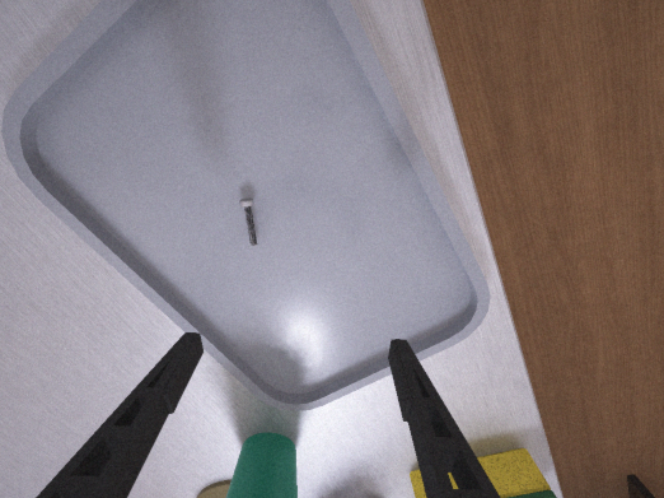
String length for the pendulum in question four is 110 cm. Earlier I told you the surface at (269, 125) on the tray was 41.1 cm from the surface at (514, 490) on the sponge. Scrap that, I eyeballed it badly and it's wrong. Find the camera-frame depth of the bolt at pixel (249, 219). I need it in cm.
15.9 cm
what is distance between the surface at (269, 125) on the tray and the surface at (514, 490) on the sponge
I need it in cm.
33.1 cm
